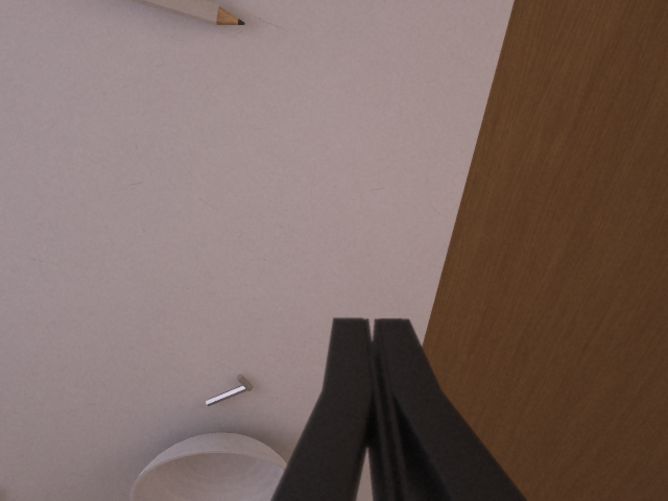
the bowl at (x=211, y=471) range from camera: 45 cm
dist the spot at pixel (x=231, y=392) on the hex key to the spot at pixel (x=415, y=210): 23 cm
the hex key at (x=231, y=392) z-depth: 38 cm
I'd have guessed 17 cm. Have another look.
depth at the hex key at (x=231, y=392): 38 cm
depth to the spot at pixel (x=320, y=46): 24 cm
